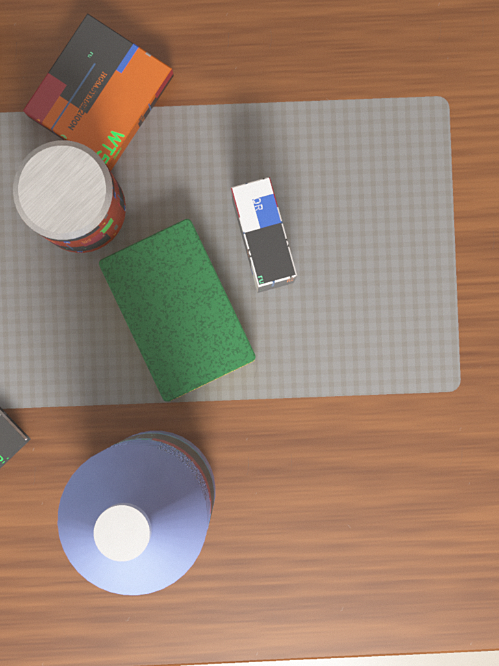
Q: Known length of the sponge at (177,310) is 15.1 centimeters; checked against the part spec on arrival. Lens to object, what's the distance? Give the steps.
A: Real span: about 15.1 cm (from the question)
Opposite edges: (143, 239), (211, 381)
Span in the image = sqrt((211 - 143)^2 + (381 - 239)^2) = 157 px
Focal length: about 1580 px
Distance = focal length * real span / span in the image = 1580 * 15.1 / 157 = 152.0 cm
